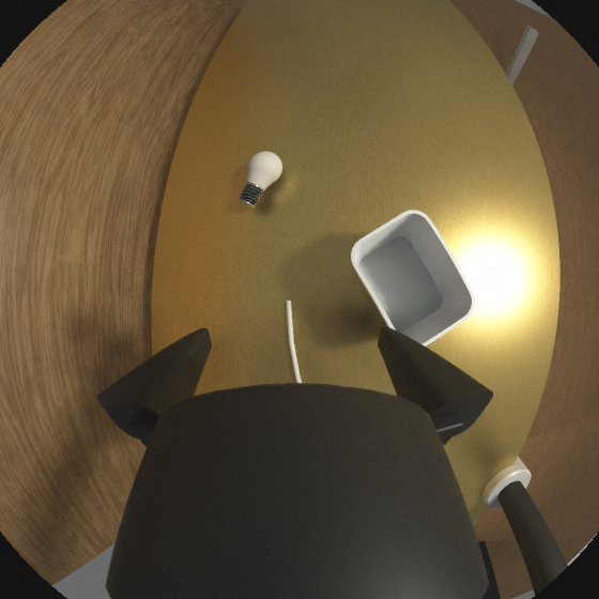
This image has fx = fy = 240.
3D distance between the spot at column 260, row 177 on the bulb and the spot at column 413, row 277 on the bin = 21.6cm
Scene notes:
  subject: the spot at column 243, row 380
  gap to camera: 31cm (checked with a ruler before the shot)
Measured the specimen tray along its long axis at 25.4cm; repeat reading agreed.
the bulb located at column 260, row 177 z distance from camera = 25.8cm
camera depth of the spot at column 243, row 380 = 31cm
